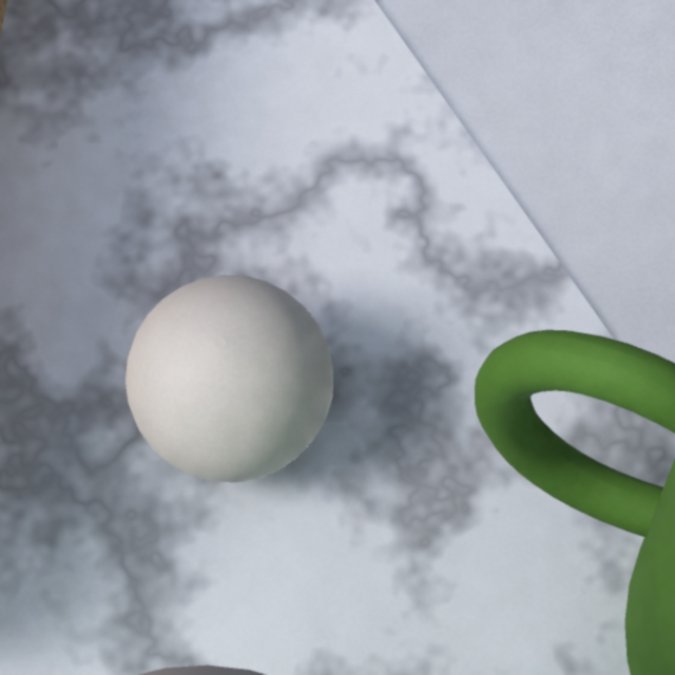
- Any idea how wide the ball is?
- About 39mm.
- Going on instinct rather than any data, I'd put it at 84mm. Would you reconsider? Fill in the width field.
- About 39mm.
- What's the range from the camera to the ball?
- About 376mm.
